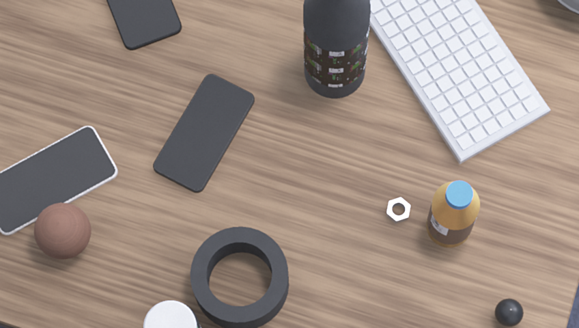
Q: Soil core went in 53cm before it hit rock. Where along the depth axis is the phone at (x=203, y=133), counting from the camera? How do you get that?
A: Physical size ≈ 14.3 cm
Endpoints: (175, 182), (232, 83)
Size in the image = √((232 − 175)² + (182 − 83)²) = 114 px
Focal length ≈ 1420 px
Depth = focal length × physical size ÷ size in the image = 1420 × 14.3 ÷ 114 = 178.1 cm
